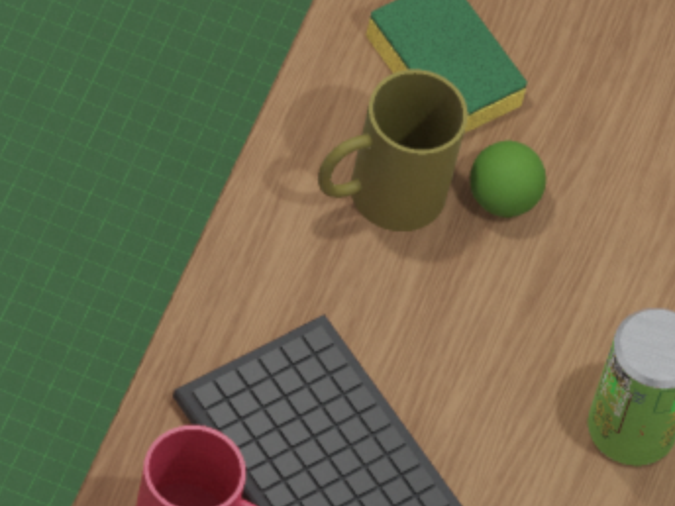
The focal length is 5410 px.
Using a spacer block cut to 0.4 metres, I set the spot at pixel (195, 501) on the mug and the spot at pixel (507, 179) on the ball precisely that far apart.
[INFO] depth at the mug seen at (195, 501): 4.49 metres
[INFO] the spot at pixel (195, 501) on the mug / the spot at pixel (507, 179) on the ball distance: 0.4 metres
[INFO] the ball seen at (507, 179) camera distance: 4.63 metres
